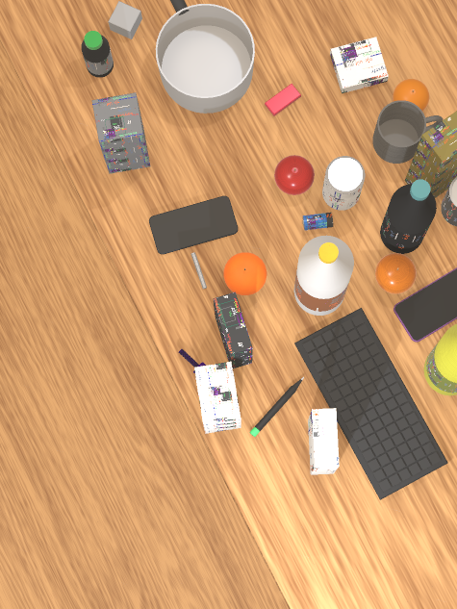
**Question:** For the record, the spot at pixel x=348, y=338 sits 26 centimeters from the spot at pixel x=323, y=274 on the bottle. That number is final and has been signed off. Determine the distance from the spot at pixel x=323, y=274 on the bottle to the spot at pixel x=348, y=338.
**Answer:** 26 centimeters.

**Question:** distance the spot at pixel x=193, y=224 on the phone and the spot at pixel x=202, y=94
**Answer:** 23 centimeters.

